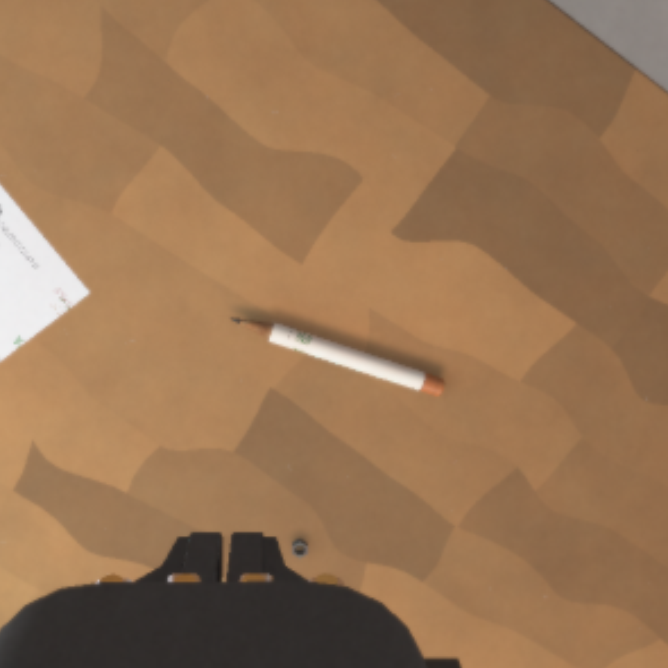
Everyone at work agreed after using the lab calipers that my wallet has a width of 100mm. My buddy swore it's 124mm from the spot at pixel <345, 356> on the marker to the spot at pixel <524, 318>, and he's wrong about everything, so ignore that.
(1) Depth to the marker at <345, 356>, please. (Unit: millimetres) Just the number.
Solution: 398
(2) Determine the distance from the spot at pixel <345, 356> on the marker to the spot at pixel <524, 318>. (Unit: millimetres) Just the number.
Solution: 108
